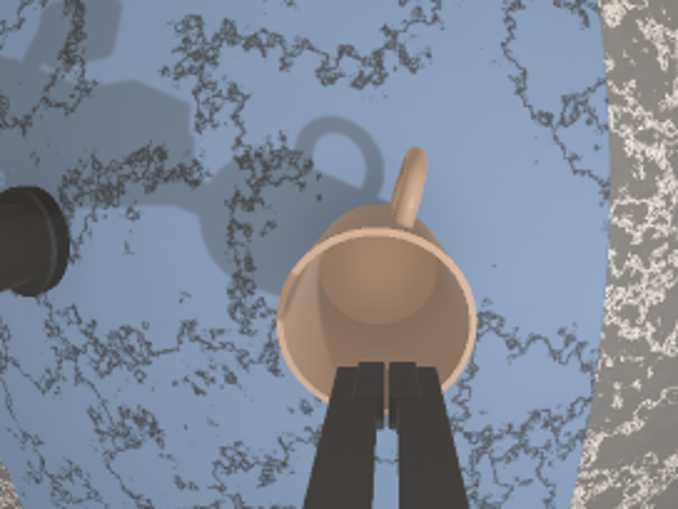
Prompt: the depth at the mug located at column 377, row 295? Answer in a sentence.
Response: The camera is 292mm from the mug located at column 377, row 295.

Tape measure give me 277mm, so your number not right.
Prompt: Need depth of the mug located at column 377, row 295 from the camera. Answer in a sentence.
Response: The camera is 277mm from the mug located at column 377, row 295.

